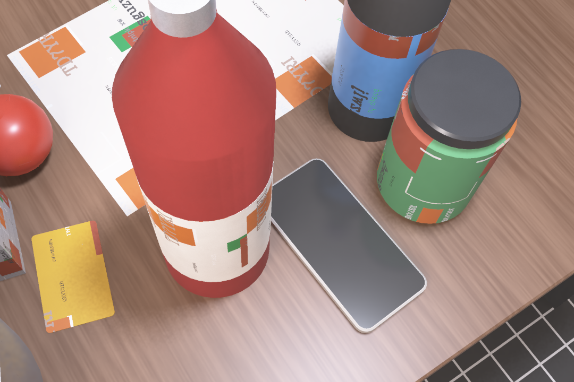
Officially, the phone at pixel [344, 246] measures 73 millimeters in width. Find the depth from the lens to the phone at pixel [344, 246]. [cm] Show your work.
Physical span = 7.3 cm (given)
Edges: (308, 269), (374, 217)
Apparent span = sqrt((374 - 308)**2 + (269 - 217)**2) = 84 px
Focal length ~ 700 px
Depth = focal length * physical span / apparent span = 700 * 7.3 / 84 = 60.8 cm
